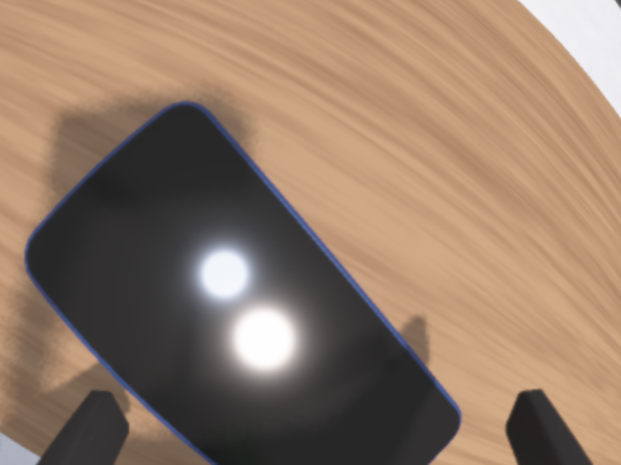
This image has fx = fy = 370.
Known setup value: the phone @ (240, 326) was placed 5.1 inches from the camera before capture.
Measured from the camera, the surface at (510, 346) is 6.7 inches away.
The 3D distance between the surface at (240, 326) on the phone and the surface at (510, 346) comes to 5.5 inches.
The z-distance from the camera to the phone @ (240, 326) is 5.1 inches.
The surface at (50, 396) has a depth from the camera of 4.6 inches.
